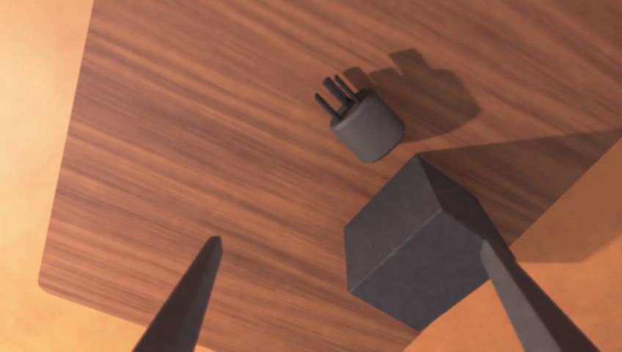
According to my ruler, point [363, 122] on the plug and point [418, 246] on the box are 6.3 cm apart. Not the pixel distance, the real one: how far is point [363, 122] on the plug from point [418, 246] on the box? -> It comes to 6.3 cm.
